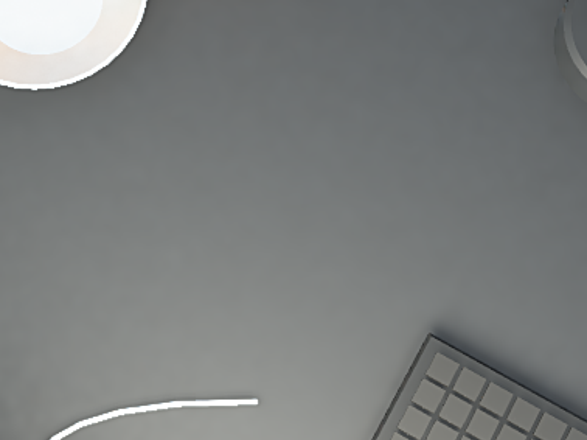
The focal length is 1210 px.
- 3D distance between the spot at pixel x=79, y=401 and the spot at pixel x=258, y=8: 0.293 meters
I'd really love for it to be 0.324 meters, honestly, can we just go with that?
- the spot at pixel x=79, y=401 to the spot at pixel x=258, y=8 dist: 0.293 meters
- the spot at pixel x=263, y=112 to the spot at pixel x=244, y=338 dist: 0.154 meters
